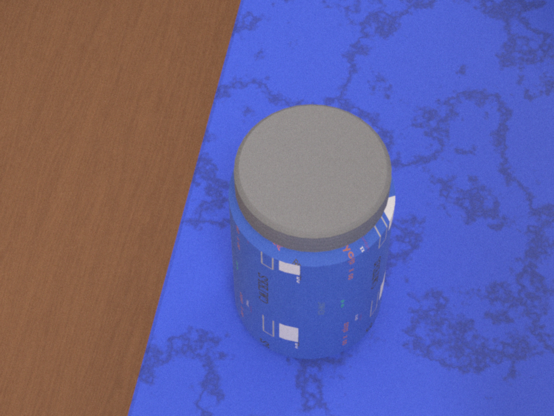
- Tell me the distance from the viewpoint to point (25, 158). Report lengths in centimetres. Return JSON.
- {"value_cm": 180.7}
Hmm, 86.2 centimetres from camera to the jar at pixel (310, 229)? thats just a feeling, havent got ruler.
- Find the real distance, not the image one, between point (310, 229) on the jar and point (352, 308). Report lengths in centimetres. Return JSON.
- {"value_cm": 7.1}
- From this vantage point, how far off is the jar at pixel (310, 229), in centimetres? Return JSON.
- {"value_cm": 53.5}
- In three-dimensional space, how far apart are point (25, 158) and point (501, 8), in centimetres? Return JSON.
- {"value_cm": 116.3}
